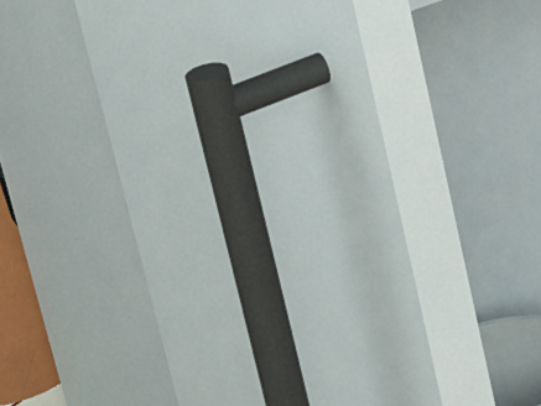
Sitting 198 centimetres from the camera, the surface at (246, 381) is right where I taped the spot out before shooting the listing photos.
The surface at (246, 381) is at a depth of 198 centimetres.
